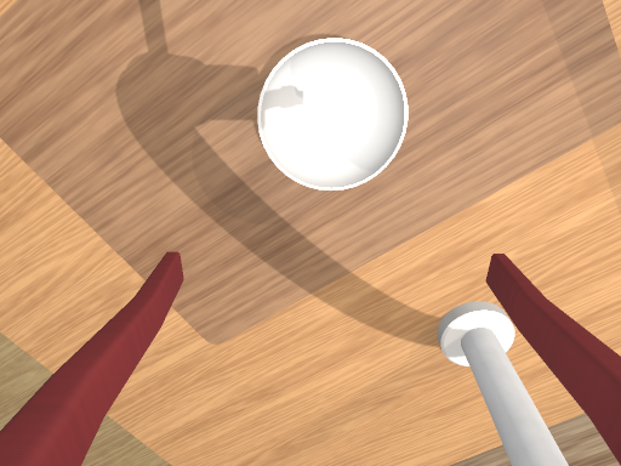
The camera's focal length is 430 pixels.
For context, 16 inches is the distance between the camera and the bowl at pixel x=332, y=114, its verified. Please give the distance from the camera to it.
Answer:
16 inches.
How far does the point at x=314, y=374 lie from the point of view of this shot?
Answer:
22.3 inches.
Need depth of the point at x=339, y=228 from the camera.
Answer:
18.4 inches.
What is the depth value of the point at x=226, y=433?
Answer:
24.5 inches.
